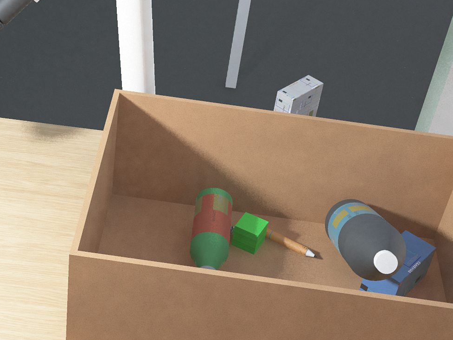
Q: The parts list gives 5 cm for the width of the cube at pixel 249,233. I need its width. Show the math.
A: Real size = 5.0 cm (from the question)
There's nothing to calculate: the width is 5.0 cm.
